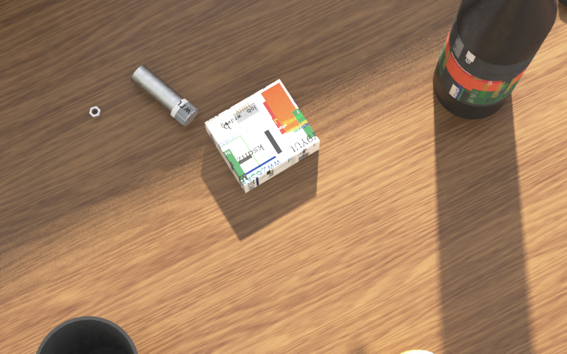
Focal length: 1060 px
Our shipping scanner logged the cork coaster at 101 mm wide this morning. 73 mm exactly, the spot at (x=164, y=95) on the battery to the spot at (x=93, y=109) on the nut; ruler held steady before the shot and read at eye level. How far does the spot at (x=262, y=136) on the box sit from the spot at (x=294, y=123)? 33 mm
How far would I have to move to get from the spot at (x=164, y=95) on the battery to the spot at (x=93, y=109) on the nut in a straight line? 73 mm
